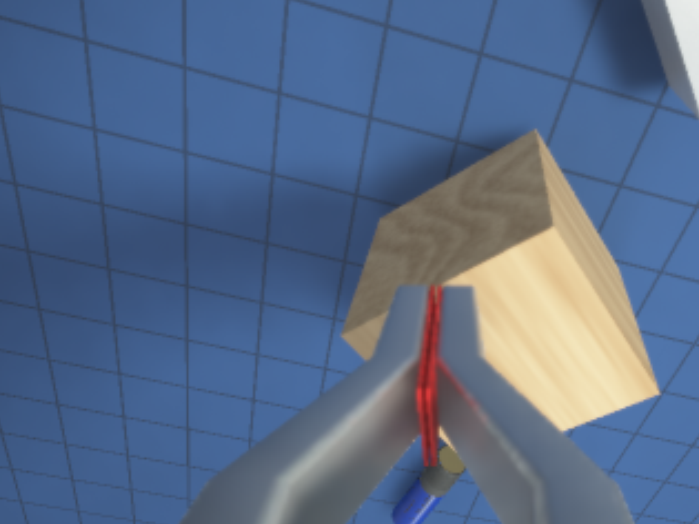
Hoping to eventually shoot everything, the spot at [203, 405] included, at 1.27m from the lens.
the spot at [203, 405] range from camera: 0.26m
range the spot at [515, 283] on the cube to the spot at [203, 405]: 0.18m
